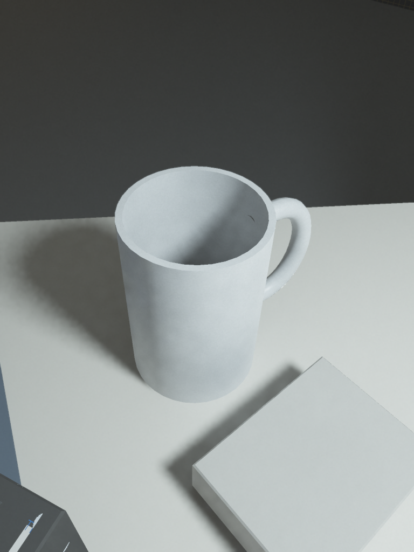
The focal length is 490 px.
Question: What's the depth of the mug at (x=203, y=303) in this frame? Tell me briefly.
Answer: 19.4cm from the camera.

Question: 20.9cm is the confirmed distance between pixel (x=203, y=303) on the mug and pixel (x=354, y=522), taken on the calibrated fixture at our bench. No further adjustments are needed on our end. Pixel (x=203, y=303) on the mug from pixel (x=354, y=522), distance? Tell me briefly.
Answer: 20.9cm

